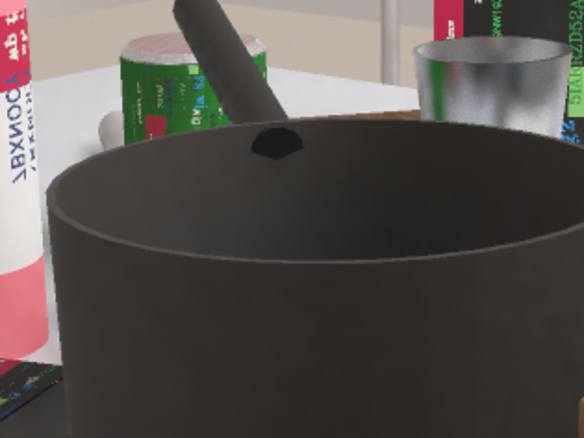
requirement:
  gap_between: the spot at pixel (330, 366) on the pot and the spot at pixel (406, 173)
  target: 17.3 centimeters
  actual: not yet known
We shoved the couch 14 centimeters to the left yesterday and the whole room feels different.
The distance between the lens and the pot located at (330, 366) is 54.2 centimeters.
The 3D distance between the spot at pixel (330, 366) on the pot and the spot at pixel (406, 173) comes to 19.4 centimeters.
